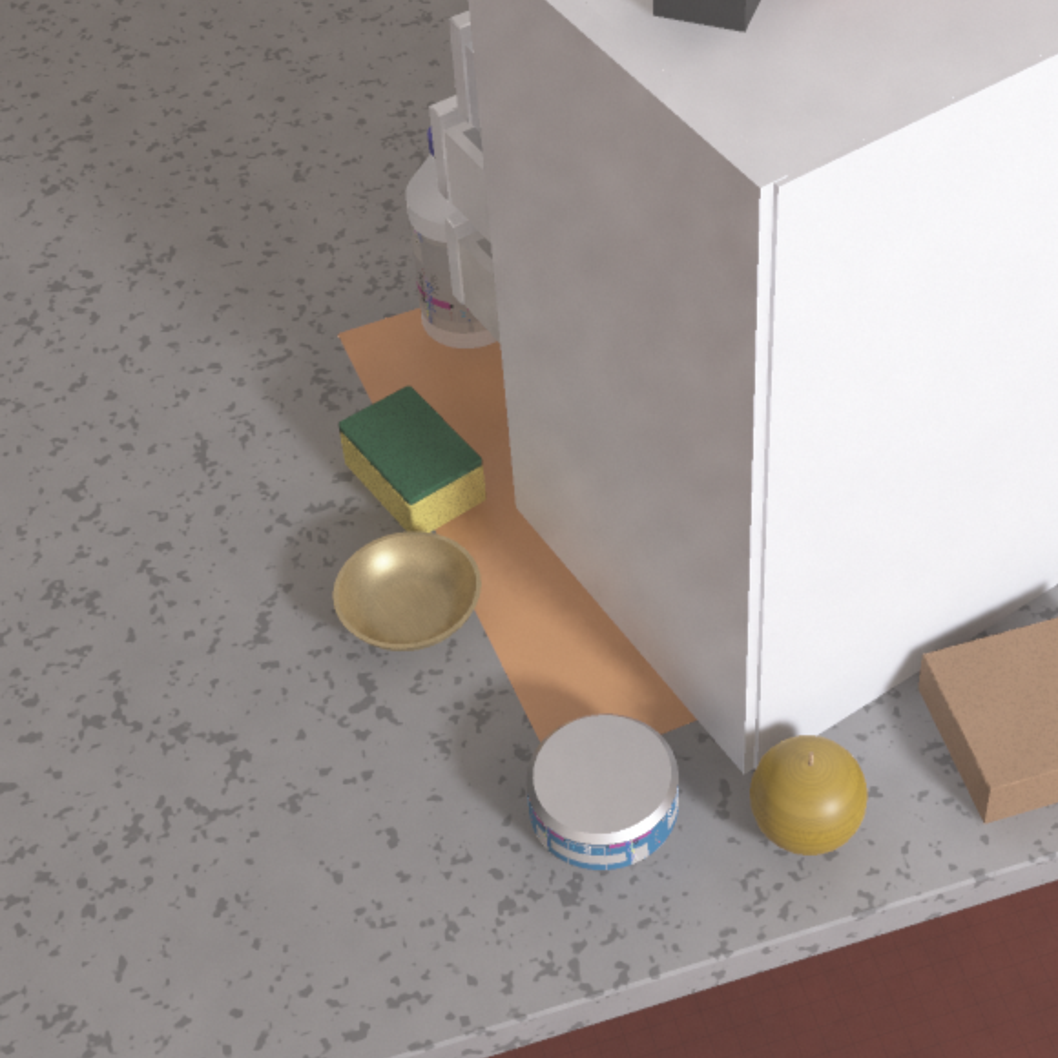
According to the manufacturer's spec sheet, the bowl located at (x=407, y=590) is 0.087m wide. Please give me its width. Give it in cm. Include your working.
True span = 8.7 cm (given)
There's nothing to calculate: the width is 8.7 cm.
